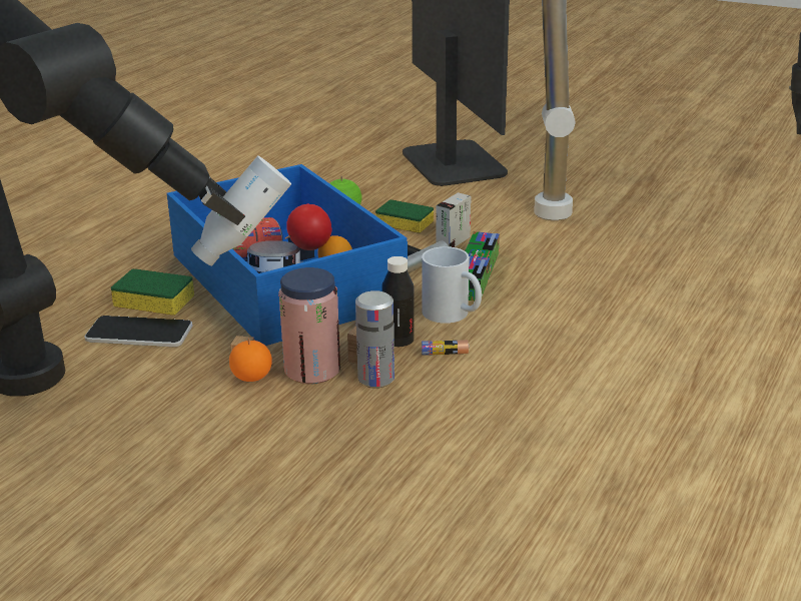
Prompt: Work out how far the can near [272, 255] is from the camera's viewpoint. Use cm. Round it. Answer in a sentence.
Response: Relative to the camera, the can near [272, 255] sits at a depth of 183 centimetres.

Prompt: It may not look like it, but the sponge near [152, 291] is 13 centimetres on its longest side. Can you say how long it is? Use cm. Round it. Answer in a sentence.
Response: The true length of the sponge near [152, 291], not its pixel size, is 13 centimetres.

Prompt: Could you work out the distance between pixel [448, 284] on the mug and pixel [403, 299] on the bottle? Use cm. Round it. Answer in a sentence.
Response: As the crow flies, pixel [448, 284] on the mug to pixel [403, 299] on the bottle is 10 centimetres.

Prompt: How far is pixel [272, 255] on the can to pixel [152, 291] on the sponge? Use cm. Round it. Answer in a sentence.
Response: The segment joining pixel [272, 255] on the can and pixel [152, 291] on the sponge has a length of 20 centimetres.

